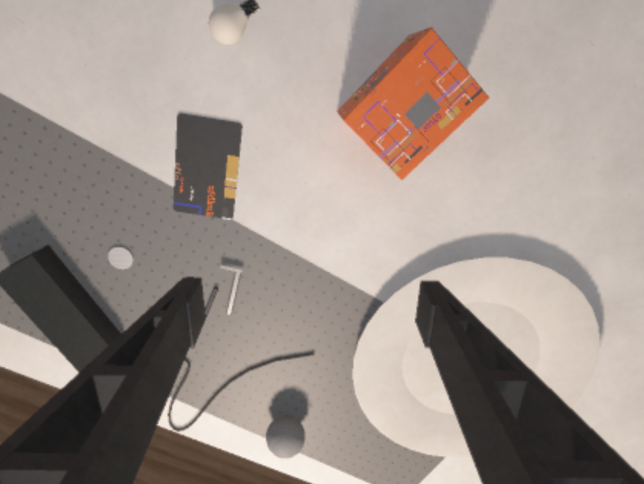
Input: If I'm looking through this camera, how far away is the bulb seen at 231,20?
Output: 11.8 inches.
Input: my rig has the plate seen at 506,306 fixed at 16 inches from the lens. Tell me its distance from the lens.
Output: 16 inches.
